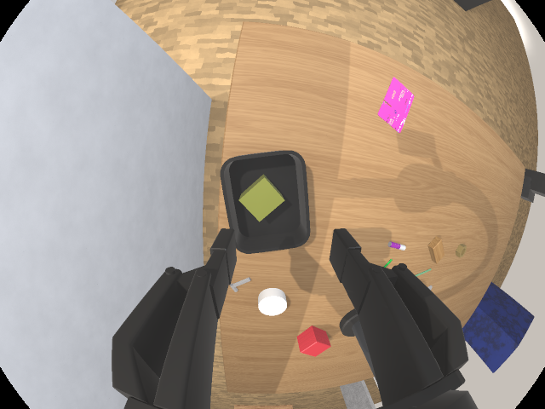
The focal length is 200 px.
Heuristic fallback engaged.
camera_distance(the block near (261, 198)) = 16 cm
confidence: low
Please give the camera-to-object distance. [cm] 24 cm.
